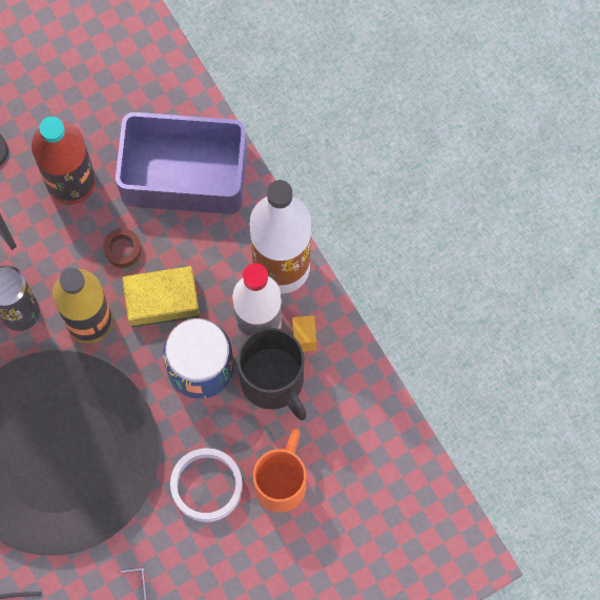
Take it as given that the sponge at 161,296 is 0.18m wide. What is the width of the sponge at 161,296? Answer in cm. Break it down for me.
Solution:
Actual size = 18.0 cm (your figure)
There's nothing to calculate: the width is 18.0 cm.
